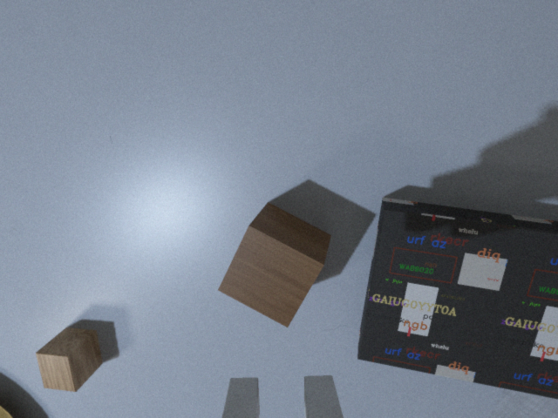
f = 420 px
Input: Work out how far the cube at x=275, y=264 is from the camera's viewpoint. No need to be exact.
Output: About 21 cm from the camera.
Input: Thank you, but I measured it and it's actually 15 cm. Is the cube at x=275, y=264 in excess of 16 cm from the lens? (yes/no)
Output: No
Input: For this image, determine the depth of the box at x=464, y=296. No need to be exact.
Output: That's 15 cm.
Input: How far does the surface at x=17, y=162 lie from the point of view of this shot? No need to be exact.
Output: The camera is 19 cm from the surface at x=17, y=162.
